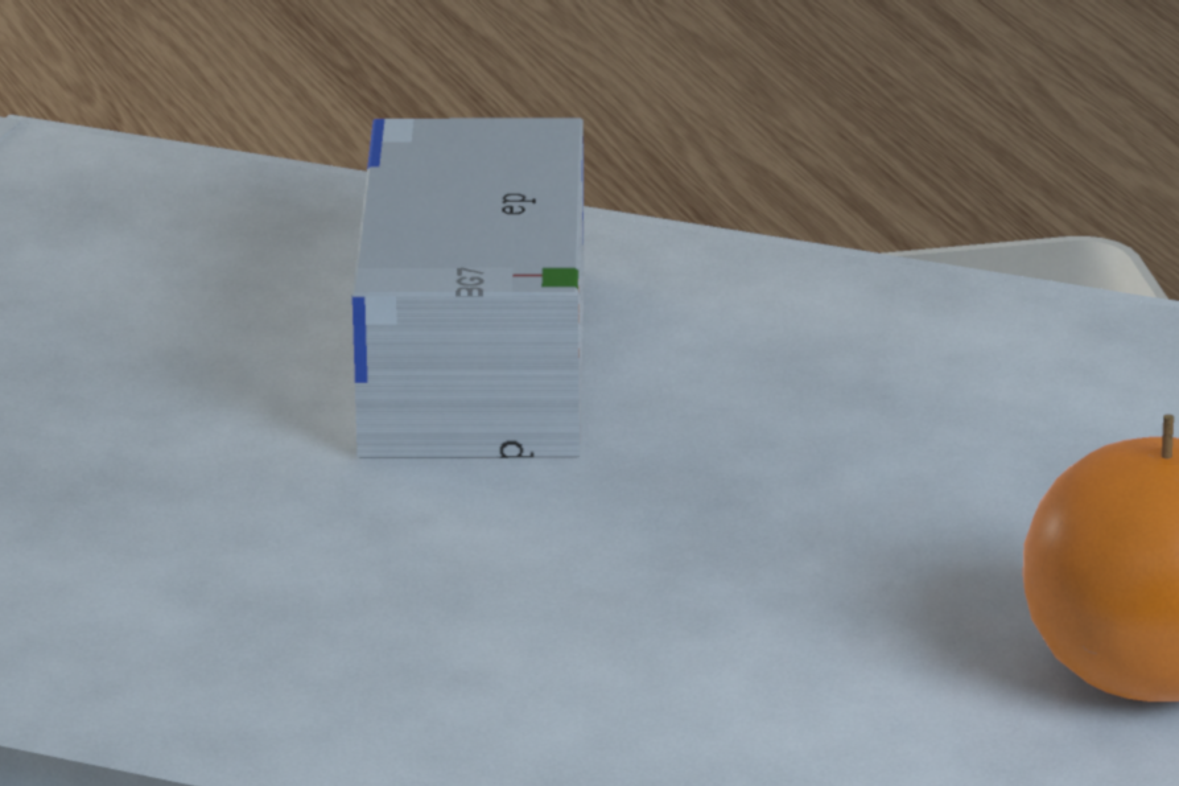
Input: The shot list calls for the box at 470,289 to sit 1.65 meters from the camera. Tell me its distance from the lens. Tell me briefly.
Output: Relative to the camera, the box at 470,289 sits at a depth of 1.22 meters.
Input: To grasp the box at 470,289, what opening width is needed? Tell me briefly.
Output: For the box at 470,289, the width is 0.06 meters.
